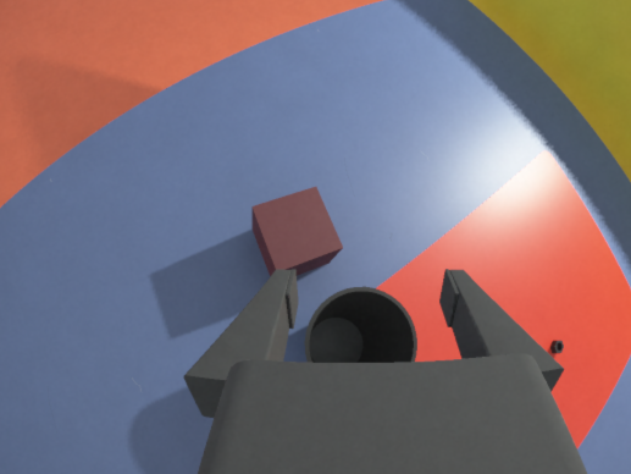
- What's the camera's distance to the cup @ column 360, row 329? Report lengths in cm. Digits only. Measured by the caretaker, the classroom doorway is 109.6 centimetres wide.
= 29.9
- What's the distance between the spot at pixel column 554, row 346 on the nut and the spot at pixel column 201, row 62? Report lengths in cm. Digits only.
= 162.4
